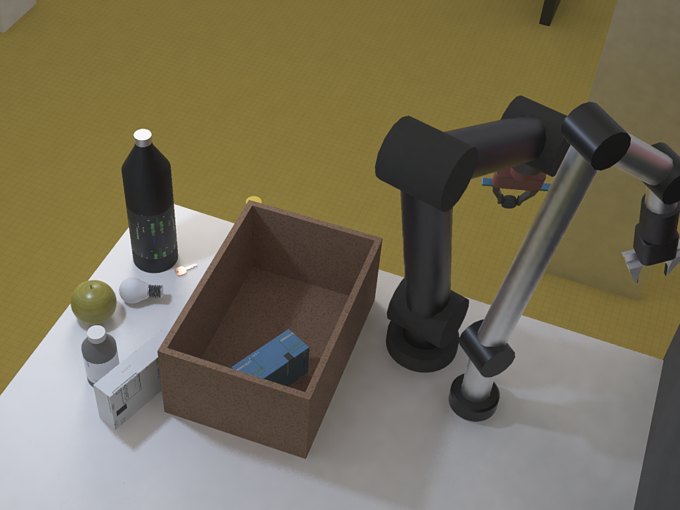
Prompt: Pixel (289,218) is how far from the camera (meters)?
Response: 1.86

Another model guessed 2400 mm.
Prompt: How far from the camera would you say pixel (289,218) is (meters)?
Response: 1.86

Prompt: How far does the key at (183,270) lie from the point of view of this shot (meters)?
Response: 1.97

